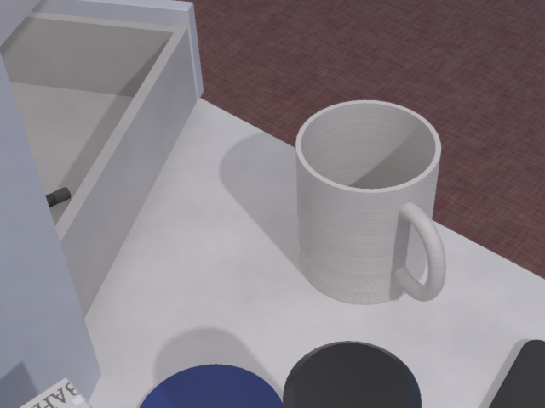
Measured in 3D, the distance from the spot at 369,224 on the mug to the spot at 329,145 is 77 millimeters.
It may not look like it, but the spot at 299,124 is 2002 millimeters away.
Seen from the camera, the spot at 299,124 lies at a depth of 2002 millimeters.
